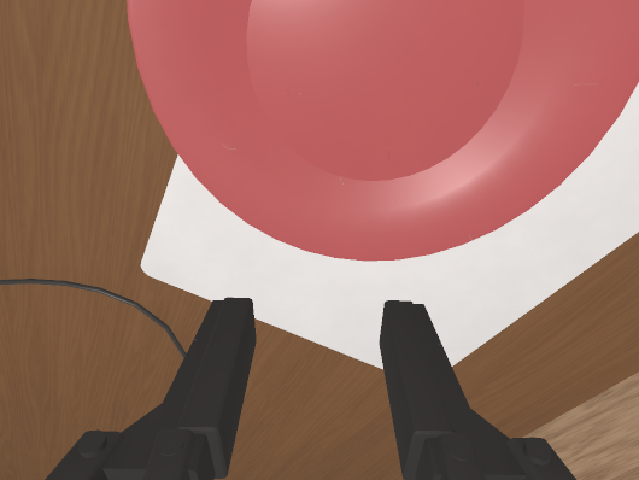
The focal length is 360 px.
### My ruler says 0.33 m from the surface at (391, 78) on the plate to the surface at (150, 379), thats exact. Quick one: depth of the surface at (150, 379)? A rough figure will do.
It's 0.34 m away.

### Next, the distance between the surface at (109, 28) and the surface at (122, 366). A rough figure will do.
Straight line: 0.28 m.

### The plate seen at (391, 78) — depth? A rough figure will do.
The depth is 0.17 m.

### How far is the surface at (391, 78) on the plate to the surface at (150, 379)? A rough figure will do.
0.33 m

